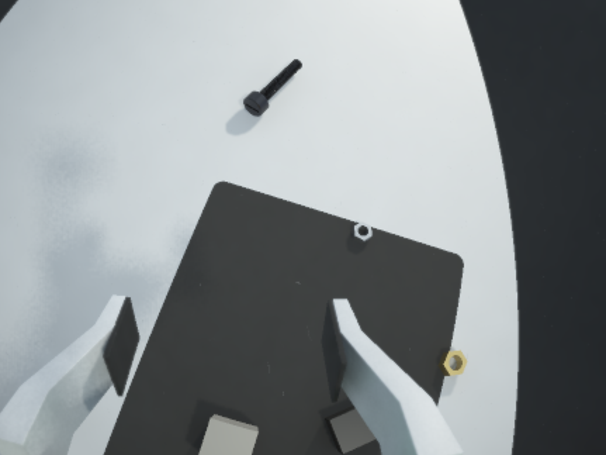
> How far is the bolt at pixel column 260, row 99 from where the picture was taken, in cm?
46.2 cm.
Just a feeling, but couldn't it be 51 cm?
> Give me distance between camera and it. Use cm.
46.2 cm.
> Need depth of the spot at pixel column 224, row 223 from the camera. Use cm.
42.5 cm.
